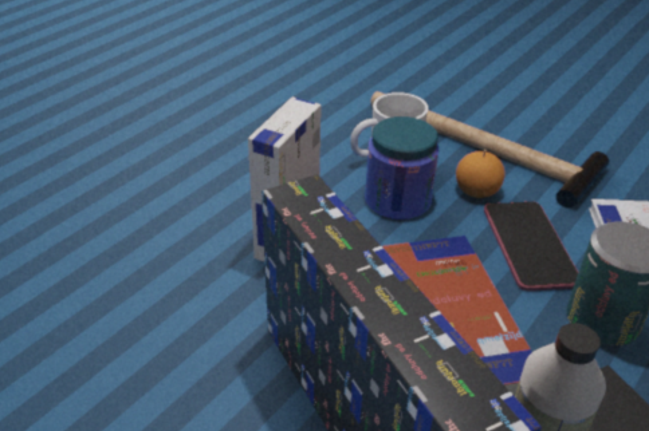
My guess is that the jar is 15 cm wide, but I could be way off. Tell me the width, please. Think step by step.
Distance from the camera ≈ 84.5 cm
Endpoints: (367, 163), (434, 172)
Size in pixels = √((434 − 367)² + (172 − 163)²) = 68 px
Focal length ≈ 700 px
Physical size = distance from the camera × size in pixels ÷ focal length = 84.5 × 68 ÷ 700 = 8.2 cm
